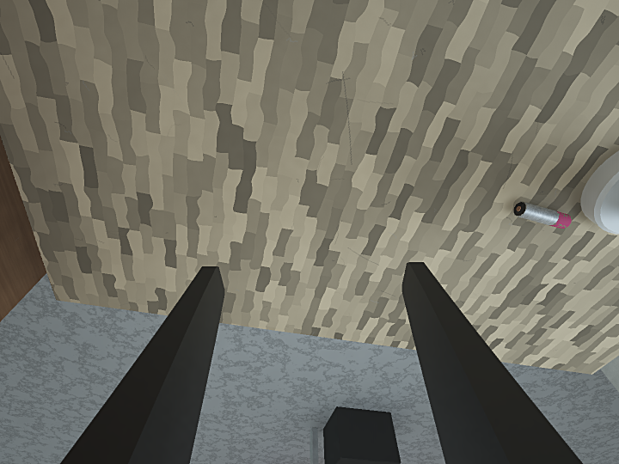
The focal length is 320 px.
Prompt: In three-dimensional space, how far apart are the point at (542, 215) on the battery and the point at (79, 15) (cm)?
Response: 39.1 cm

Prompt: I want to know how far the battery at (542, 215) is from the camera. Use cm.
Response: It's about 28.8 cm away.

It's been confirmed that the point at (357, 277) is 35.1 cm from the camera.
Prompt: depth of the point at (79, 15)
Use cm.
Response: 20.9 cm.

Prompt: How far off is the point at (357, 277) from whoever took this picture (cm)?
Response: I'll go with the given 35.1 cm.

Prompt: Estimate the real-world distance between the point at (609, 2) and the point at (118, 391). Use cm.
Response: 32.9 cm

